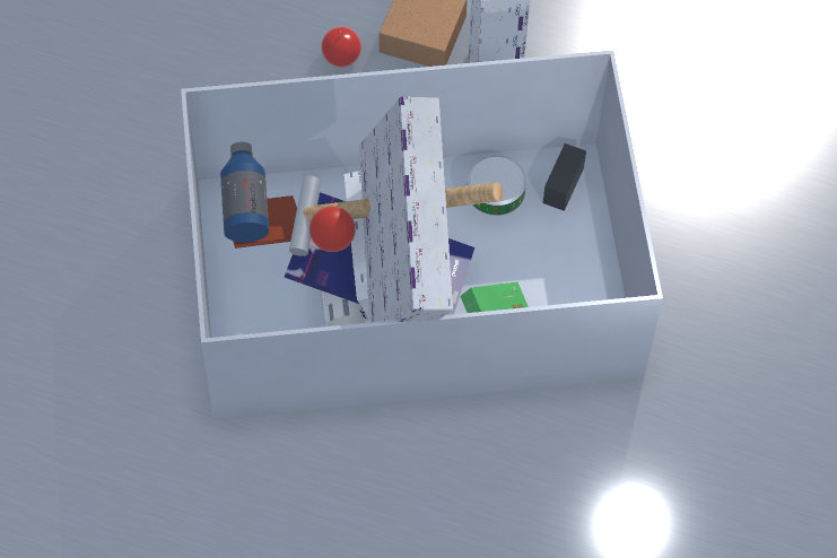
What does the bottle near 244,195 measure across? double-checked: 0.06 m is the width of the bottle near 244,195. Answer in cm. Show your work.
Real size = 6.0 cm (as stated)
No estimate is needed, so the answer is 6.0 cm.
